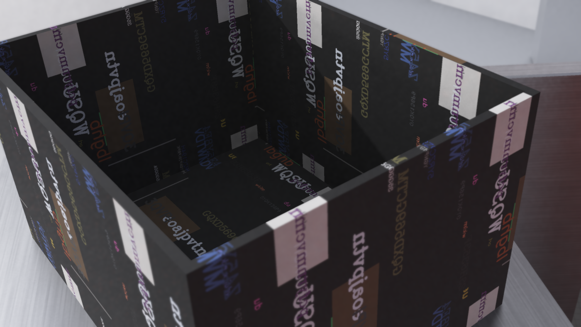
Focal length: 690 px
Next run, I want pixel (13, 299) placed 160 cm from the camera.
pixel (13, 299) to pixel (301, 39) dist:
13.1 cm.
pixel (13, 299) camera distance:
22.5 cm.
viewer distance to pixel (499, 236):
19.3 cm.
